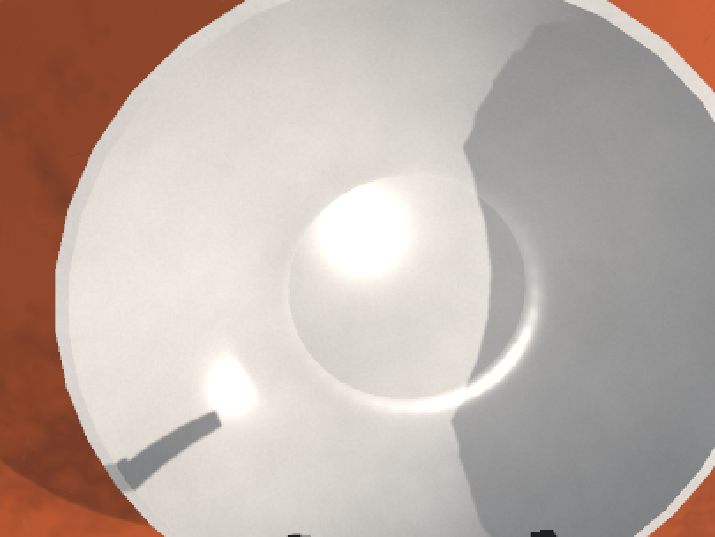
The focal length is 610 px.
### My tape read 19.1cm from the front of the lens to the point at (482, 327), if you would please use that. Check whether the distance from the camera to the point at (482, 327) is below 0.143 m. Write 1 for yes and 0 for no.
0

